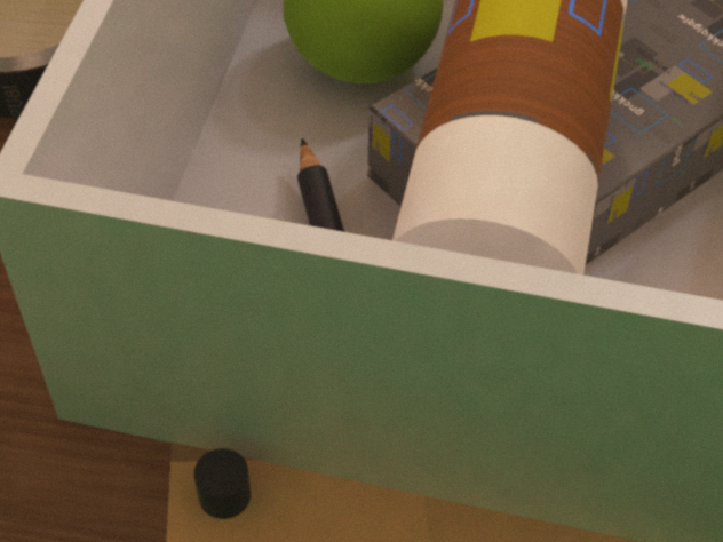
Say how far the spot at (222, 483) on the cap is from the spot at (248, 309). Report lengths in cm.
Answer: 7.5 cm.
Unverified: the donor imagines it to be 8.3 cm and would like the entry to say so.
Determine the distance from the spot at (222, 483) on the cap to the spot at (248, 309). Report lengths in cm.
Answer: 7.5 cm.
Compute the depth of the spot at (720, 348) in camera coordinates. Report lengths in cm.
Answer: 32 cm.
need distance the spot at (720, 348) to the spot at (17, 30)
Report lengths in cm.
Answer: 31.8 cm.
